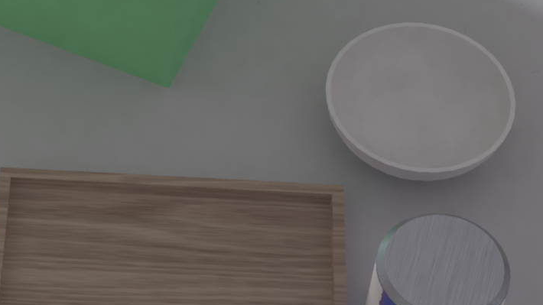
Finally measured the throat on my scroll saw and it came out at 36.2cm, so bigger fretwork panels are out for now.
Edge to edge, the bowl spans 11.8cm.
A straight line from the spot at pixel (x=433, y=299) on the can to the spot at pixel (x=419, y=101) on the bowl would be 24.3cm long.
